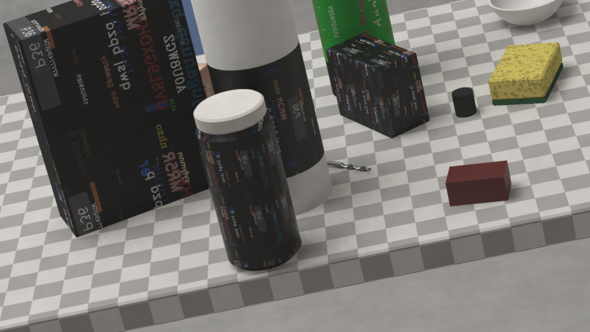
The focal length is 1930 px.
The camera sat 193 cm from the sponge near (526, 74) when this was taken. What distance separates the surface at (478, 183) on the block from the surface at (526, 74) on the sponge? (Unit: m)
I get 0.21m.

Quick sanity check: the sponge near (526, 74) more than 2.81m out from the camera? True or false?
false

